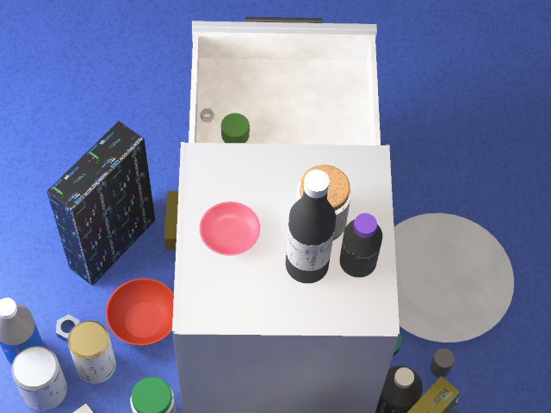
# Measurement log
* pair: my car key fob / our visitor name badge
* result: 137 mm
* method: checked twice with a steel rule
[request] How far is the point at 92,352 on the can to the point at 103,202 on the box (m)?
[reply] 0.24
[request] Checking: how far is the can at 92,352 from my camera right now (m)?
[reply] 1.85
